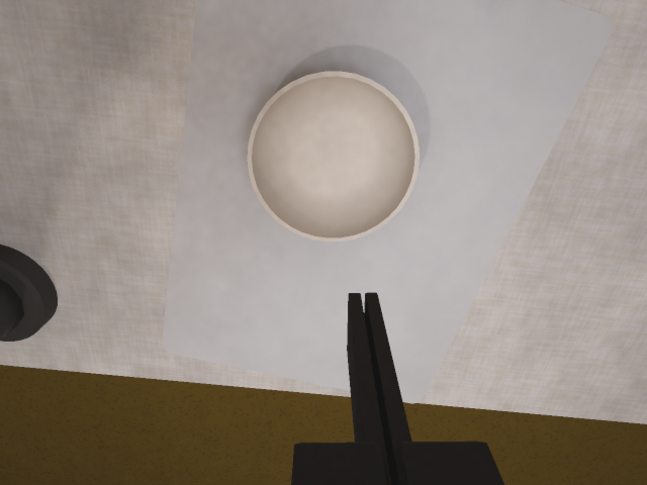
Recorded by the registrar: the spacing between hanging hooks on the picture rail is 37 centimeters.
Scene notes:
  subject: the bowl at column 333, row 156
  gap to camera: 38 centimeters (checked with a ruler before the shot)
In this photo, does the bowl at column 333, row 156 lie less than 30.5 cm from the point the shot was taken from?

No

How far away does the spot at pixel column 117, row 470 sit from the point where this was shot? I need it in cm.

201.1

